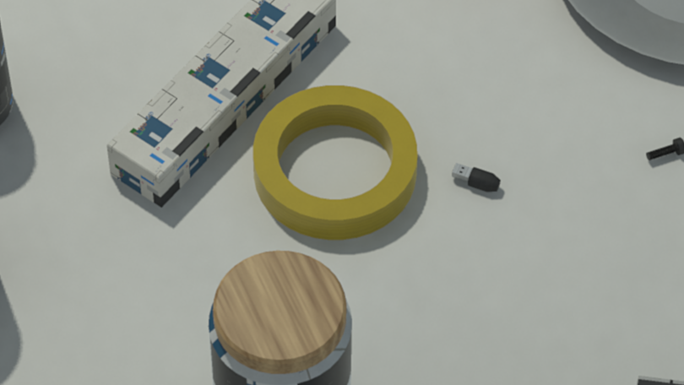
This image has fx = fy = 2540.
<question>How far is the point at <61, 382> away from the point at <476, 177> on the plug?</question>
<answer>The Euclidean distance from the point at <476, 177> on the plug to the point at <61, 382> measures 1 foot.</answer>
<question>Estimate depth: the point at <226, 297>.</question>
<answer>The distance between the lens and the point at <226, 297> is 4.8 feet.</answer>
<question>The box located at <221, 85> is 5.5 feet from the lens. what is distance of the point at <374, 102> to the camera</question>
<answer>Along the camera's viewing axis, the point at <374, 102> is 5.5 feet out.</answer>
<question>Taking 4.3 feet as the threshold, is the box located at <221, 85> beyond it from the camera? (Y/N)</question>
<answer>Y</answer>
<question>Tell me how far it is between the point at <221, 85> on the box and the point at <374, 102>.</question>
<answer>The distance from the point at <221, 85> on the box to the point at <374, 102> is 0.3 feet.</answer>
